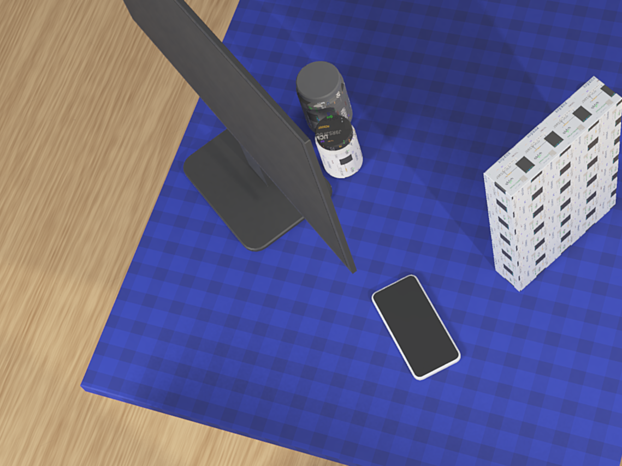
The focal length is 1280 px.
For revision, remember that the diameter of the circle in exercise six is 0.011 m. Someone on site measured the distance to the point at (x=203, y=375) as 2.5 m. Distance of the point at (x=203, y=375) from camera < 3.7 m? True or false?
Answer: True.
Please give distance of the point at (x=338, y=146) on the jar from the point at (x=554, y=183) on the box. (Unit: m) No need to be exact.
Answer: 0.5 m.
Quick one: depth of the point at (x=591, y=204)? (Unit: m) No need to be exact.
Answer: 2.4 m.
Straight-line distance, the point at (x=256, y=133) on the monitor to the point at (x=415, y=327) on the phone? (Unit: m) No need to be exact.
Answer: 0.5 m.
